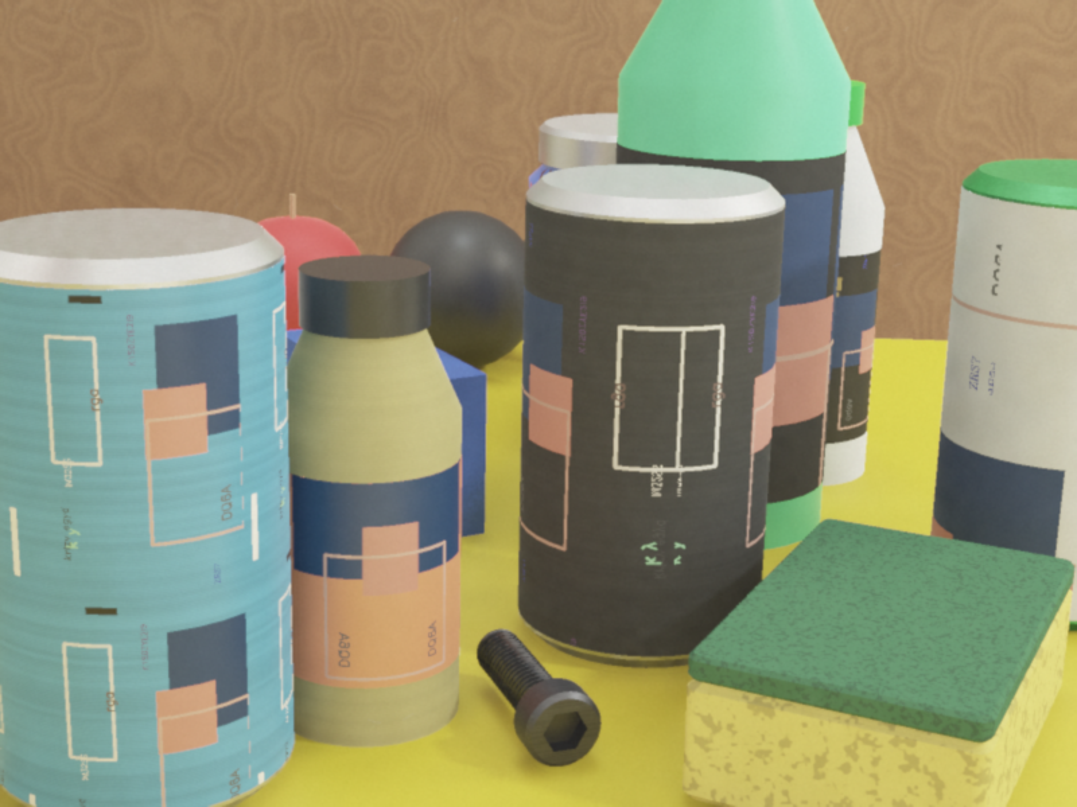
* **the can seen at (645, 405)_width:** 6.4 cm
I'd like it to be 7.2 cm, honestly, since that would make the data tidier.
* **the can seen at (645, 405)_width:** 6.4 cm
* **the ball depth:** 69.1 cm
